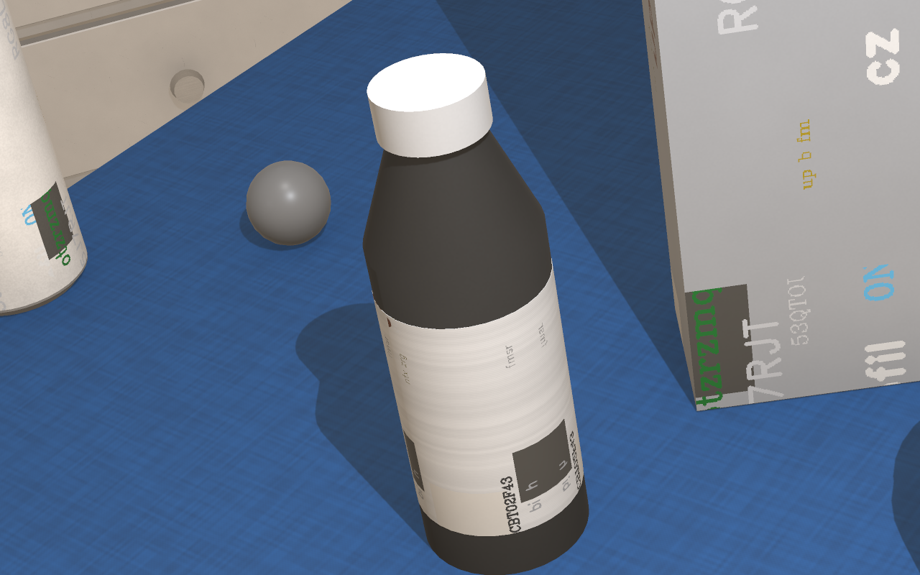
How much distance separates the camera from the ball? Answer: 65.7 centimeters.
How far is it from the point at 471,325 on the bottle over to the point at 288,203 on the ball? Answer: 20.6 centimeters.
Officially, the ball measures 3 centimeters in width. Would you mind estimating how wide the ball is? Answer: 3 centimeters.
